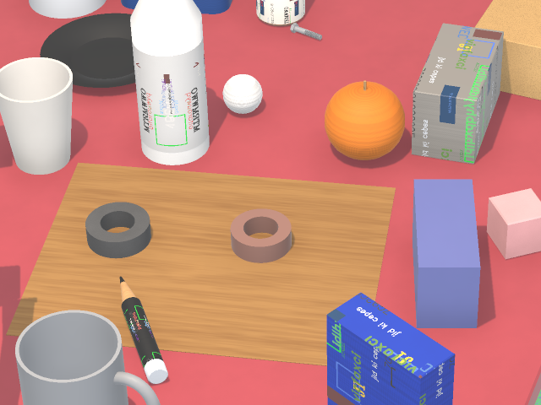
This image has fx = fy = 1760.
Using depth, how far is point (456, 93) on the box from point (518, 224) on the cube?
around 0.16 meters

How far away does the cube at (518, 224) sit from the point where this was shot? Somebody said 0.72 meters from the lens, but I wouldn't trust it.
around 1.57 meters

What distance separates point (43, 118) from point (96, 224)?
around 0.12 meters

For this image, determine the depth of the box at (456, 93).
around 1.66 meters

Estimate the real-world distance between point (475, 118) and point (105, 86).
around 0.39 meters

